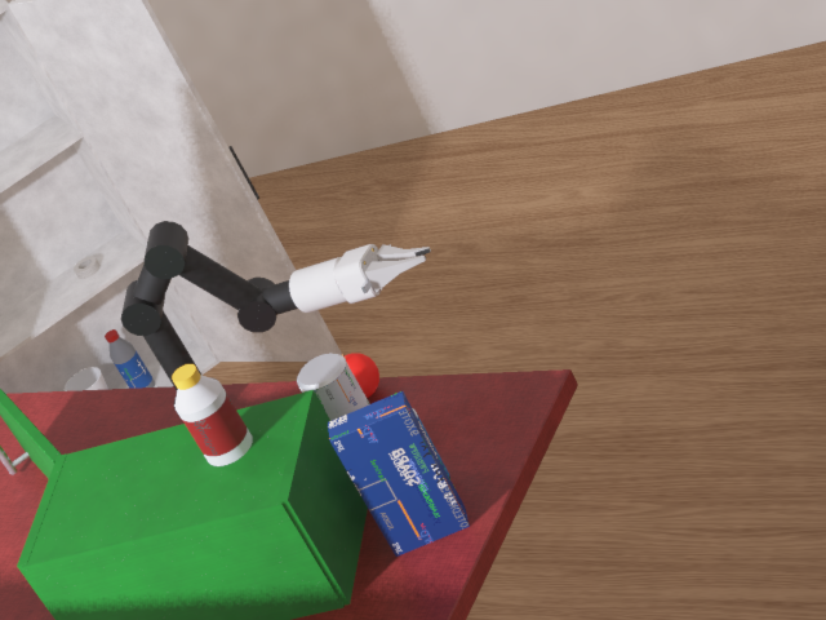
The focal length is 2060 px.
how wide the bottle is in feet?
It measures about 0.2 ft.
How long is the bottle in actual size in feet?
Estimated 0.4 ft.
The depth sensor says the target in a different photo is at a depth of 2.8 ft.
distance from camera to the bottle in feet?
Depth: 7.7 ft.
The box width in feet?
Approximately 0.3 ft.
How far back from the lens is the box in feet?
Somewhere near 7.7 ft.
